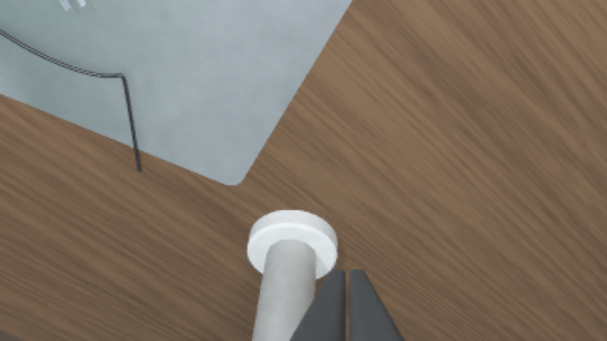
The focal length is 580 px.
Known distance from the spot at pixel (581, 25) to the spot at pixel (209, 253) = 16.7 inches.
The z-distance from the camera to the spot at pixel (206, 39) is 18.3 inches.
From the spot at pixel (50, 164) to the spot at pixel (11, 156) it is 1.4 inches.
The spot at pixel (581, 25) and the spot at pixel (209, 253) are 16.7 inches apart.
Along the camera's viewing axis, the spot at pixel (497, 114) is 19.3 inches out.
